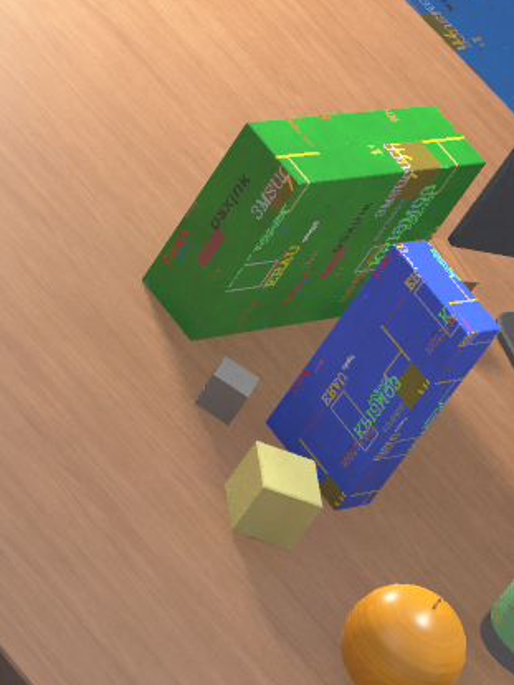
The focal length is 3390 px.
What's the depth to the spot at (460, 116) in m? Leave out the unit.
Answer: 2.95
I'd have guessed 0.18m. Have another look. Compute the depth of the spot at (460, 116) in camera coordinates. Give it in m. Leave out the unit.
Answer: 2.95
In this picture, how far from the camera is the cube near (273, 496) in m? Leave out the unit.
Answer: 2.32
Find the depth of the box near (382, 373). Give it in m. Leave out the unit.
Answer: 2.37
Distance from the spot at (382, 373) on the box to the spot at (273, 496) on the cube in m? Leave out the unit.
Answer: 0.13
